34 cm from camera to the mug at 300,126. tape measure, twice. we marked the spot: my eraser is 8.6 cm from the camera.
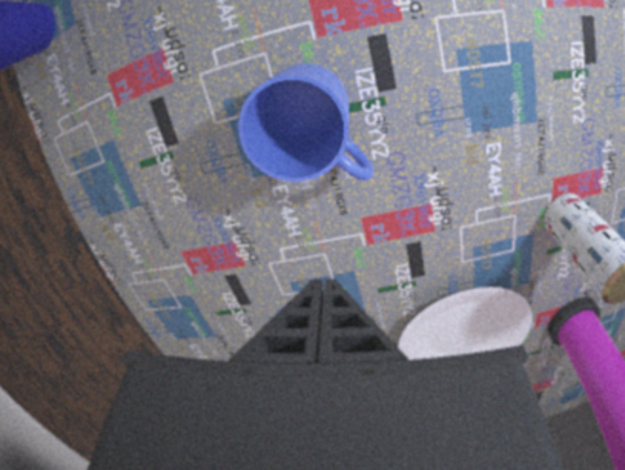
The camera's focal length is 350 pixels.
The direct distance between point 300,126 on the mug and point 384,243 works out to 17 cm.
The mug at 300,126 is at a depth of 34 cm.
